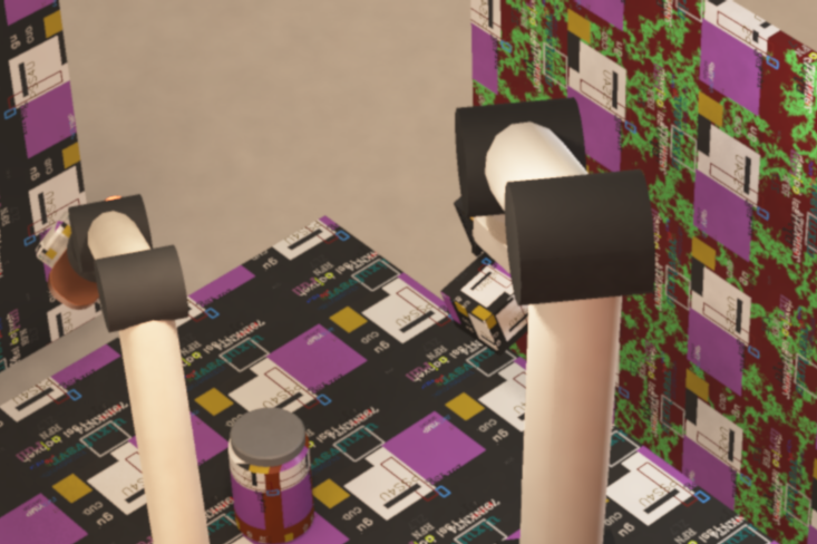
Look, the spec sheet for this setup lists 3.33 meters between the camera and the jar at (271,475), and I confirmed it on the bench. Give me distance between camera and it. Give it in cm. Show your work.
Distance from the camera = 333.0 cm, as given
So the depth is 333.0 cm.
